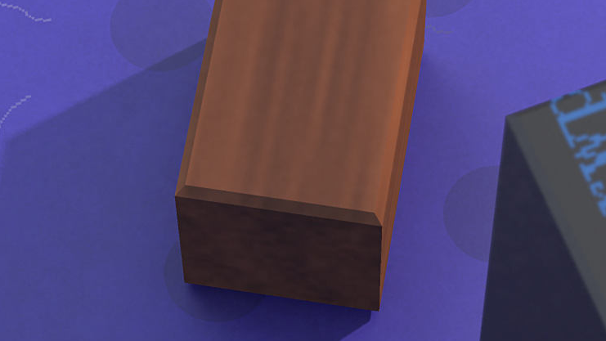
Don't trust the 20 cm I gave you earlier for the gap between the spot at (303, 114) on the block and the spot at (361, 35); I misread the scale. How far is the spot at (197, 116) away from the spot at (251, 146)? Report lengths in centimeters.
~1 cm
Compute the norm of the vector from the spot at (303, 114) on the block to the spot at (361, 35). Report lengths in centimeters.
~1.7 cm
